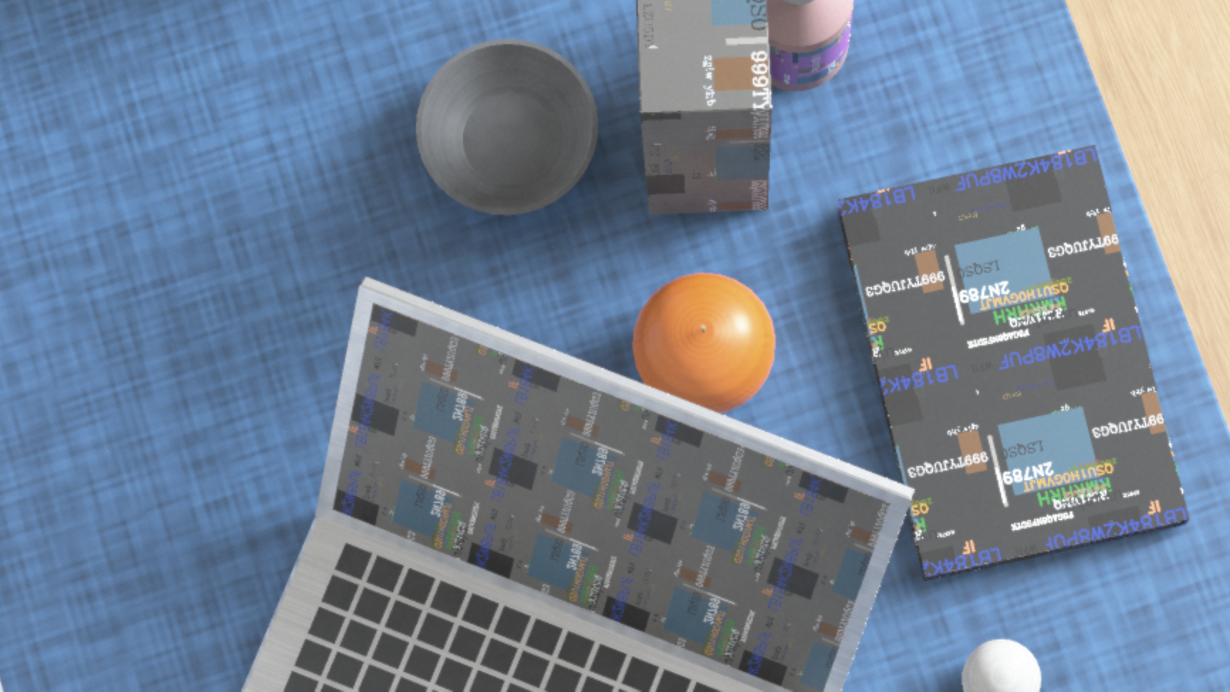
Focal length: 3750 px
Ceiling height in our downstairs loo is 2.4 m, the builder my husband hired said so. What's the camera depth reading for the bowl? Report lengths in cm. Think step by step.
True span ~ 10.2 cm
Edge pixels: (416, 126), (597, 126)
Span in pixels = 597 - 416 = 181 px
Depth = focal length * true span / span in pixels = 3750 * 10.2 / 181 = 211.3 cm
